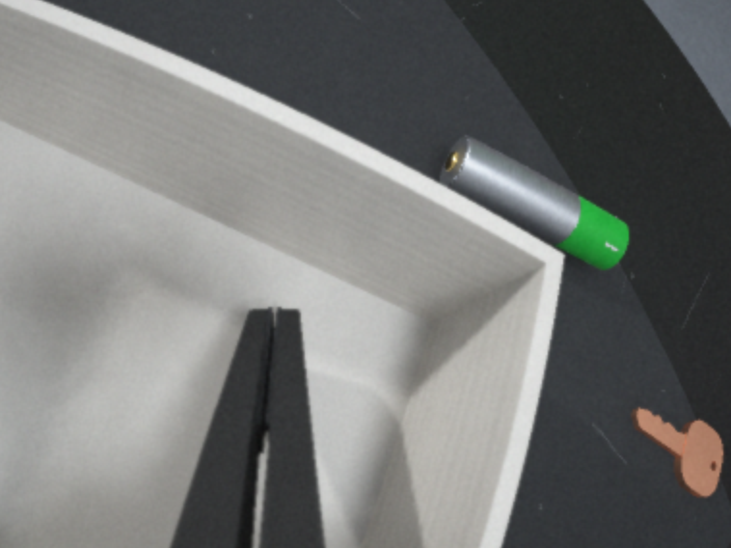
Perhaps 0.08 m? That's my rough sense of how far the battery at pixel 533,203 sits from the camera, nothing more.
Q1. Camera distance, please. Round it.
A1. 0.17 m

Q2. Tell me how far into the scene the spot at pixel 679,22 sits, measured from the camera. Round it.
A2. 2.07 m

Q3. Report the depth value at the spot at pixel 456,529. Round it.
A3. 0.1 m

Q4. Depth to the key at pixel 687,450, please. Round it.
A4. 0.18 m

